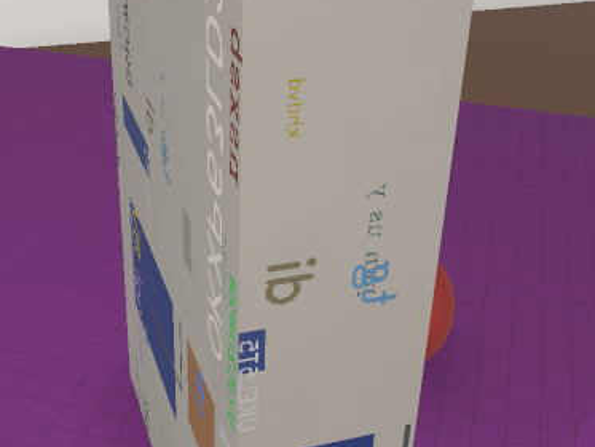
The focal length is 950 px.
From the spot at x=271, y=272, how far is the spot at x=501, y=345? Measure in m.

0.311

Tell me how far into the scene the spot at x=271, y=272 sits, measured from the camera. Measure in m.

0.244

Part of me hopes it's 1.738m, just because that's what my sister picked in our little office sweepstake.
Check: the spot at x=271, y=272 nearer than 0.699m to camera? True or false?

True

